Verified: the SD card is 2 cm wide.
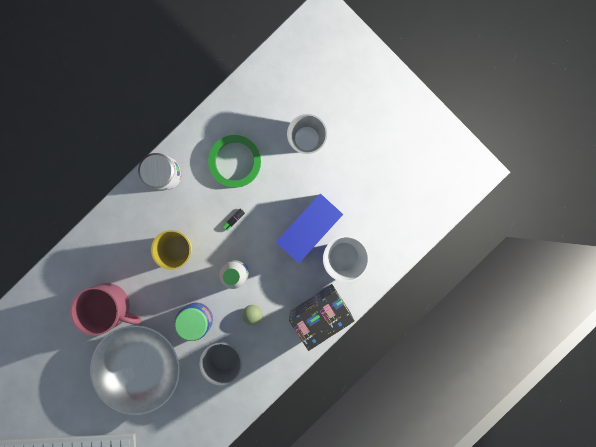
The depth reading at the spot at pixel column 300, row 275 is 182 cm.
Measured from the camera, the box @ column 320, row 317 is 165 cm away.
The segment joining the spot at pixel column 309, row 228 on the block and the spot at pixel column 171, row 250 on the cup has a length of 29 cm.
